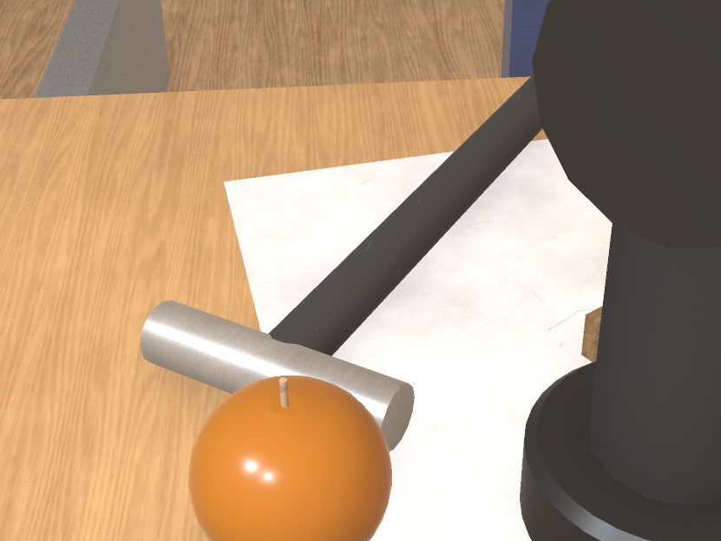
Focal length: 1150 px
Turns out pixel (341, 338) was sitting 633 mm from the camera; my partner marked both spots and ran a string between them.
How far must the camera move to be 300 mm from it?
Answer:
That would be 333 mm.
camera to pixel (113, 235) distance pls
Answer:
That's 758 mm.
